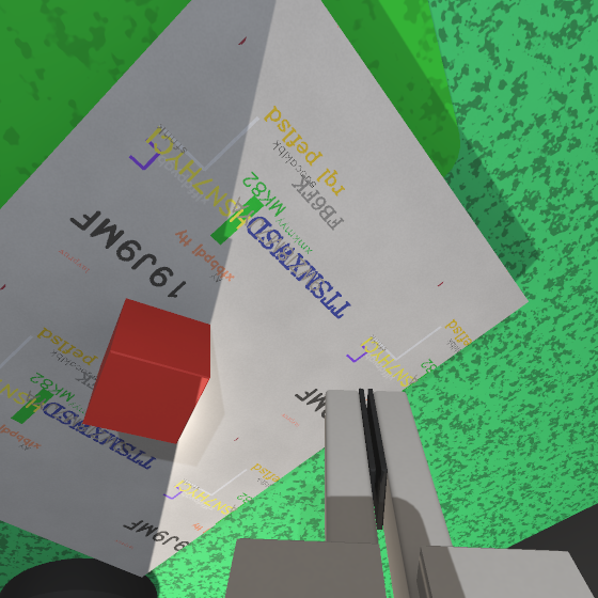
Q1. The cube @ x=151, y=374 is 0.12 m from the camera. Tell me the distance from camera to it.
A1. 0.12 m

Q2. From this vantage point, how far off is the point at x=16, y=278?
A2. 0.128 m

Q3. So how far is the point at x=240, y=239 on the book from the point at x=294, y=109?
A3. 0.037 m

